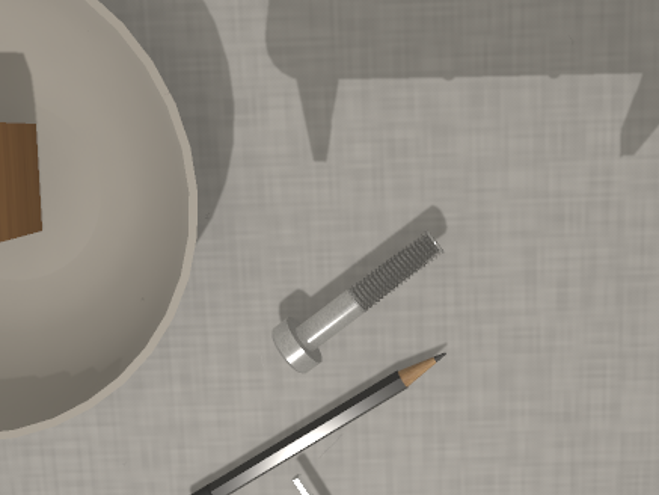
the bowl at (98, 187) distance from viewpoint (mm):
287
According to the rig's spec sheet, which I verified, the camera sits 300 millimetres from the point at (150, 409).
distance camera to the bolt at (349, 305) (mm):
268
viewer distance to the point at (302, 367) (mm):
270
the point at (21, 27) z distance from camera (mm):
262
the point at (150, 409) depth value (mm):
300
